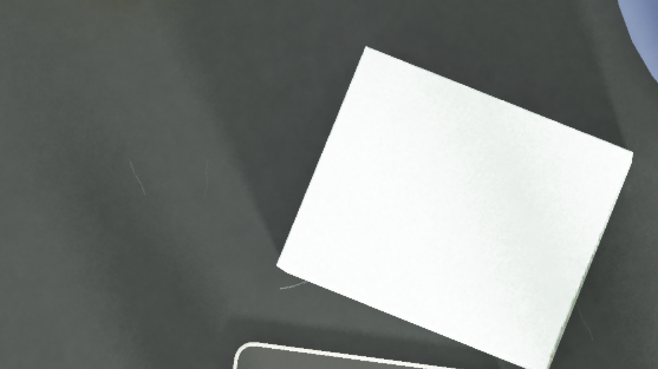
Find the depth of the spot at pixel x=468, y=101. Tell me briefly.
Roughly 1.89 metres from the viewpoint.
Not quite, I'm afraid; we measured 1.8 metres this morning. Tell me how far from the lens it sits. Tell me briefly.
1.8 metres.
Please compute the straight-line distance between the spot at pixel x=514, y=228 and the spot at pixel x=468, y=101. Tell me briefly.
Straight line: 0.07 metres.
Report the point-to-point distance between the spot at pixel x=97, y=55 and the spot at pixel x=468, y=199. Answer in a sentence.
I get 0.22 metres.
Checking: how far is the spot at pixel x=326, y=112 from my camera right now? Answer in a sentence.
It's 1.87 metres away.
